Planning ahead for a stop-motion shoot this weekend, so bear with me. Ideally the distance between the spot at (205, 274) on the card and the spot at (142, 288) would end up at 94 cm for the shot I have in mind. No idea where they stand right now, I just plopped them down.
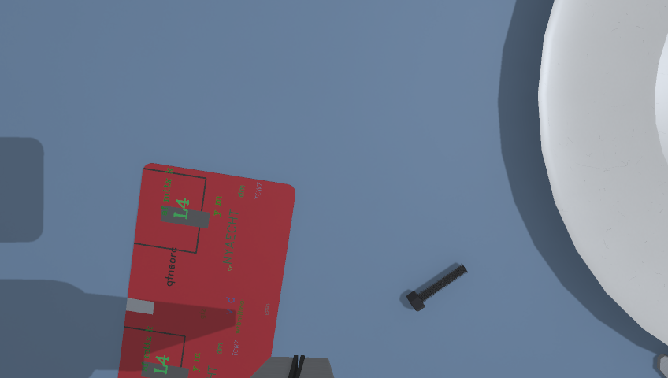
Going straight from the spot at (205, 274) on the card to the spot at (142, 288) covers 2.3 cm.
